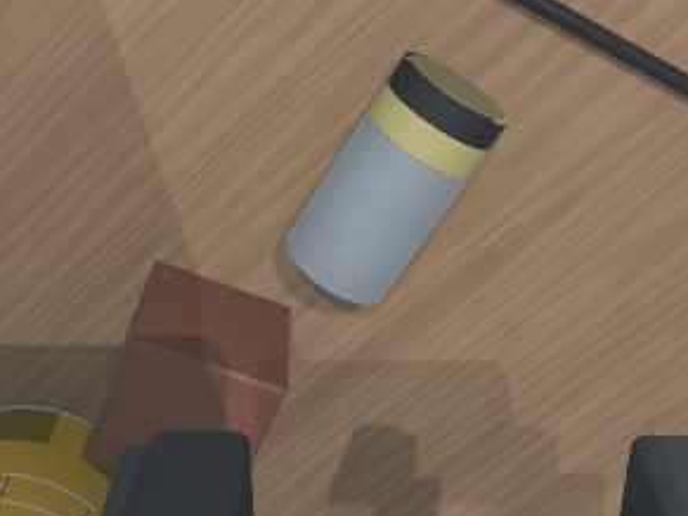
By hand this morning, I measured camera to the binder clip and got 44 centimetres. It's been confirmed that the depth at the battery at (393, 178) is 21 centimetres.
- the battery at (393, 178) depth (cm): 21
